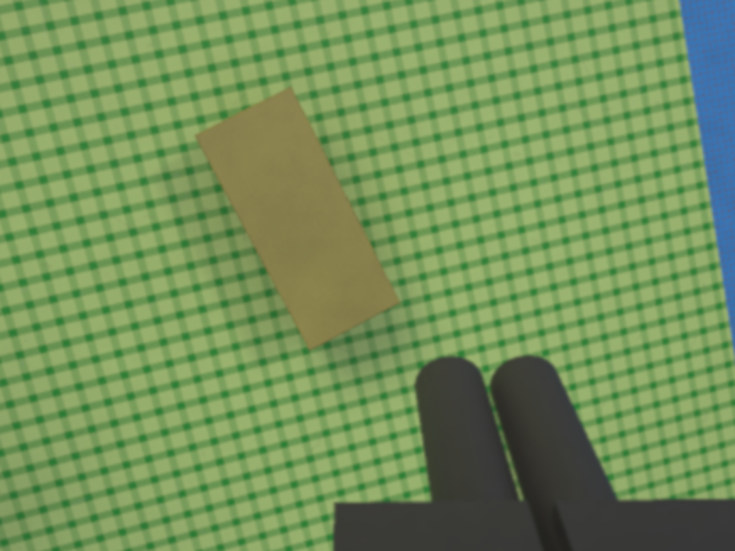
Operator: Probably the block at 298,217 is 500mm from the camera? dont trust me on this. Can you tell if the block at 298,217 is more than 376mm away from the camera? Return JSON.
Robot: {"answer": false}
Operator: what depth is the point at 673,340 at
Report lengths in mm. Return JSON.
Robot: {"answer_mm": 347}
